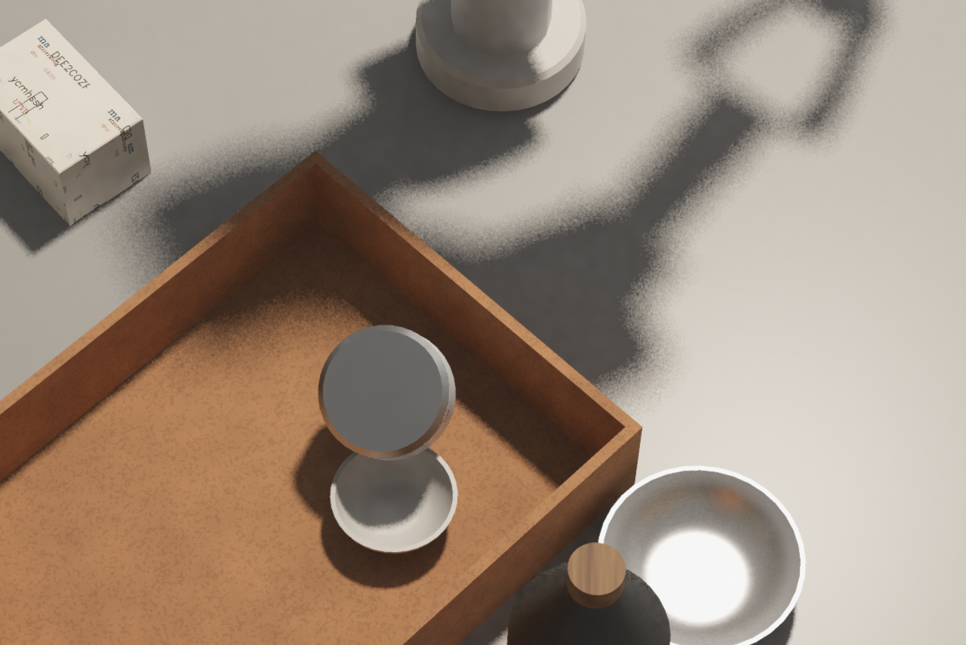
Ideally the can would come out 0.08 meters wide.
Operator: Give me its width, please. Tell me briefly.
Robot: It's about 0.09 meters across.
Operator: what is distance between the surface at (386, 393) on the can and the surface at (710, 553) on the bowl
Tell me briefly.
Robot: Just about 0.23 meters.
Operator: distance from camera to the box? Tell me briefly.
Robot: Its depth is about 1.81 meters.
